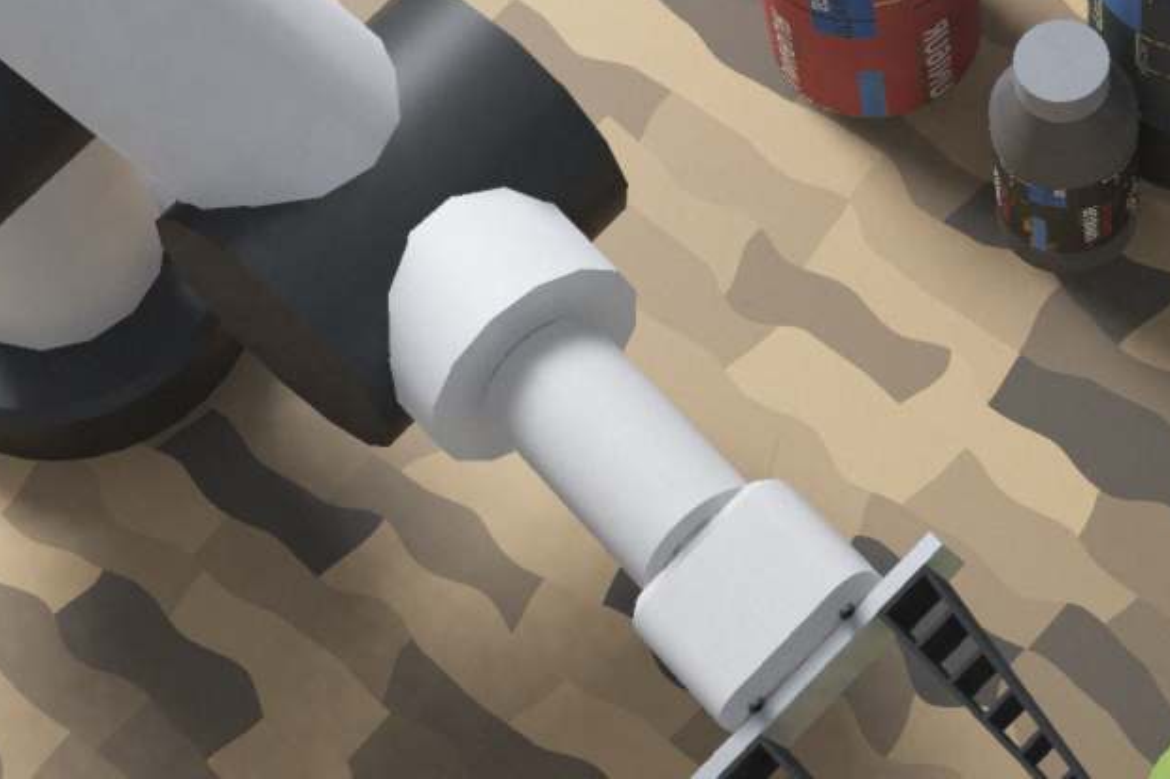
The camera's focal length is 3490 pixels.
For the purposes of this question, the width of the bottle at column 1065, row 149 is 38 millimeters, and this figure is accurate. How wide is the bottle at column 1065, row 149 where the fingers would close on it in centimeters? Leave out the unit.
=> 3.8
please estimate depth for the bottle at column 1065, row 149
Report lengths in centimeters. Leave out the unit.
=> 90.4
